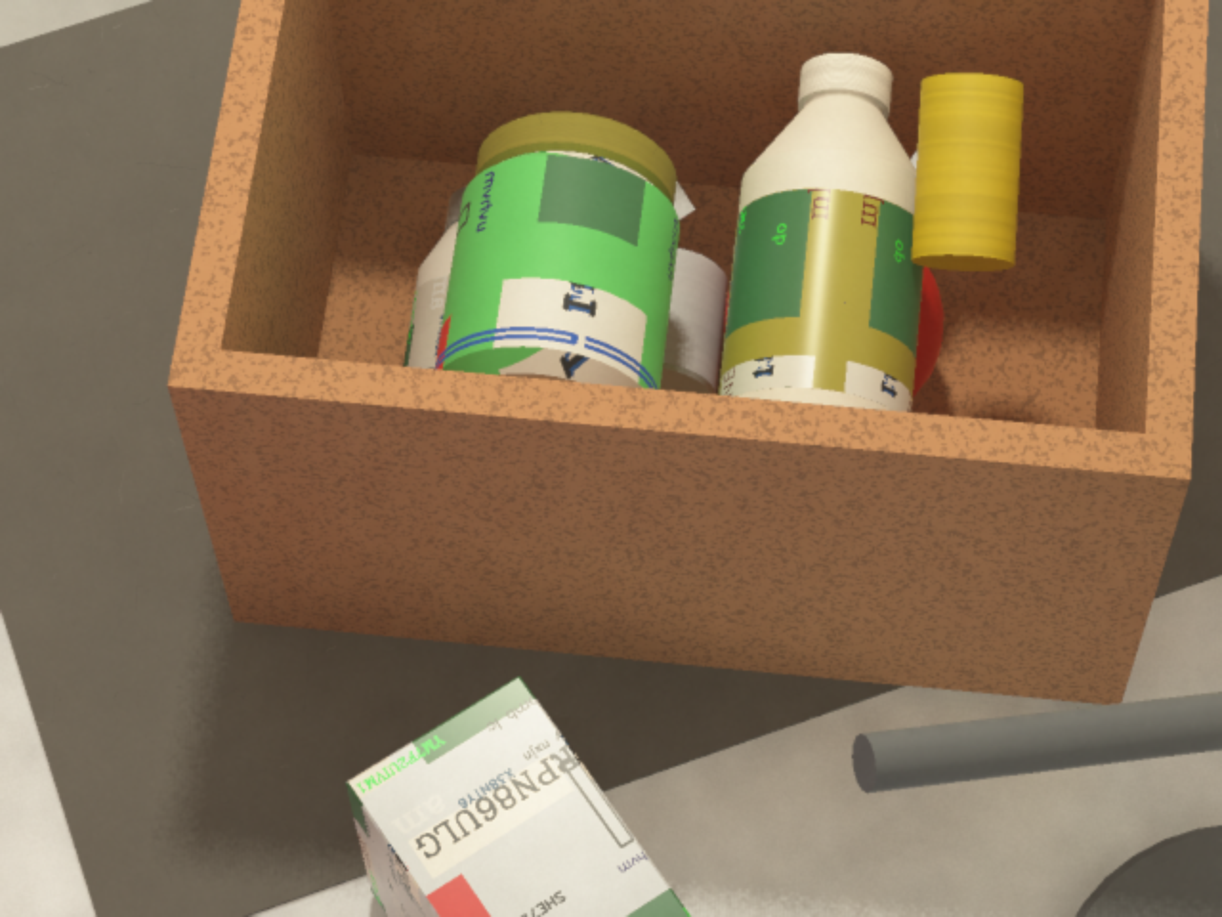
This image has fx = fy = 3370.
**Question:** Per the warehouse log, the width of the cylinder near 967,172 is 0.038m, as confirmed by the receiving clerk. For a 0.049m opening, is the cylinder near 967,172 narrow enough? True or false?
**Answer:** True.

